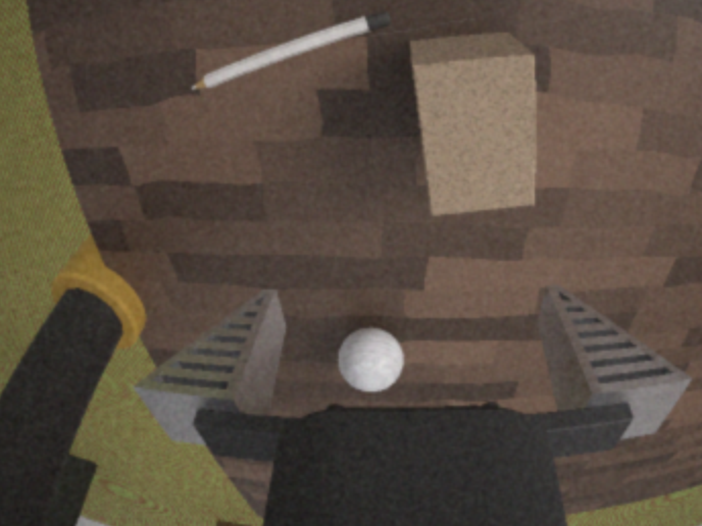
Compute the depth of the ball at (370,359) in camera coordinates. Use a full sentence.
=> The depth of the ball at (370,359) is 12 inches.
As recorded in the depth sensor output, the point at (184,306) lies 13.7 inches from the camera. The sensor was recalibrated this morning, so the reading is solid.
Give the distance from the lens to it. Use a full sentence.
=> The point at (184,306) is at a depth of 13.7 inches.
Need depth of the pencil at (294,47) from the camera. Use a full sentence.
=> Measured from the camera, the pencil at (294,47) is 8.1 inches away.
